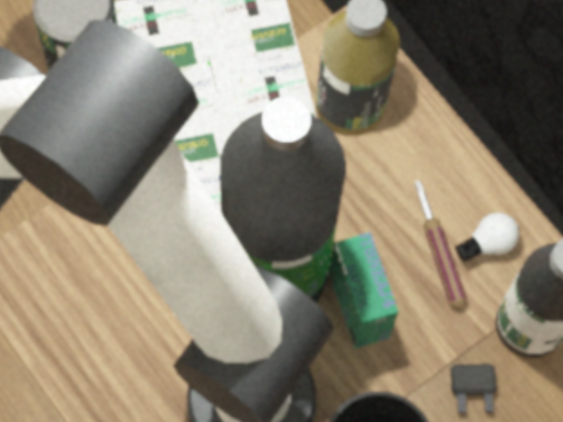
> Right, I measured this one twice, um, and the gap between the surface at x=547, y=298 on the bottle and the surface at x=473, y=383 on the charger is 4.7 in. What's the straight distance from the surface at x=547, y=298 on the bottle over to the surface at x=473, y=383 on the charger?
4.7 in
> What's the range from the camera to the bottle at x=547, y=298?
39.2 in
